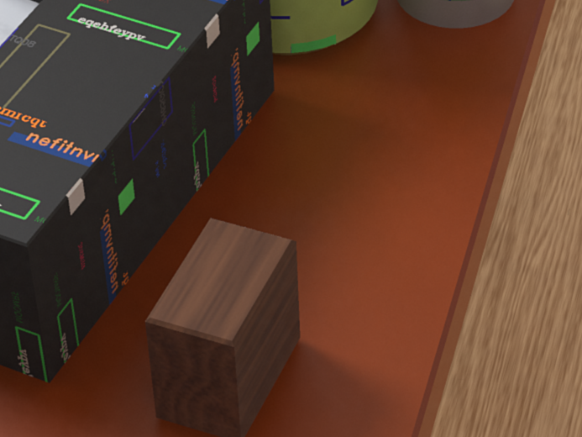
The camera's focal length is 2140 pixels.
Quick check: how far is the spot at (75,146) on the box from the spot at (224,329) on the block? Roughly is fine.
roughly 9 cm
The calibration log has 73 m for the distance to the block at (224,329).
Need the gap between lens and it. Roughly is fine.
It looks closer to 73 cm, so I'd double-check that 73 m.
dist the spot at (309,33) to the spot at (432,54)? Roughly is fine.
roughly 5 cm
